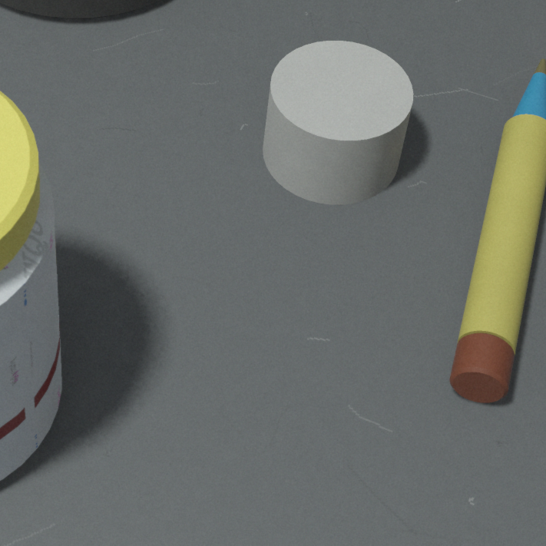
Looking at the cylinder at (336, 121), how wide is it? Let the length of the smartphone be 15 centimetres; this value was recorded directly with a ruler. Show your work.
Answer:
Distance from the camera ≈ 45.3 cm
Edge pixels: (267, 114), (406, 131)
Apparent size = sqrt((406 - 267)^2 + (131 - 114)^2) = 140 px
Focal length ≈ 1420 px
Actual size = distance from the camera * apparent size / focal length = 45.3 * 140 / 1420 = 4.5 cm
